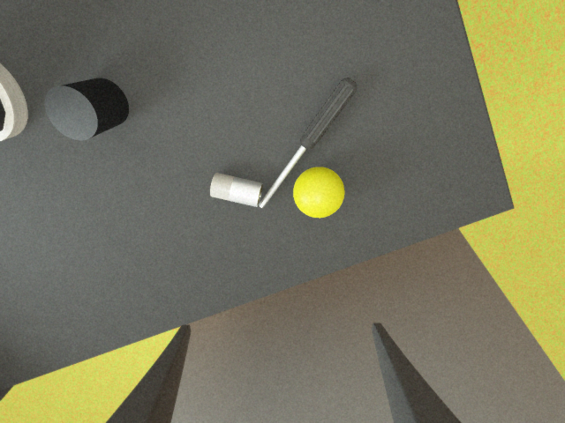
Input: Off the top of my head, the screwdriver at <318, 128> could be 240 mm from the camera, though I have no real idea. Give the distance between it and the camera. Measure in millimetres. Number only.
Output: 281
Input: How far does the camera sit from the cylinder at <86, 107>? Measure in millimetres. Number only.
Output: 259
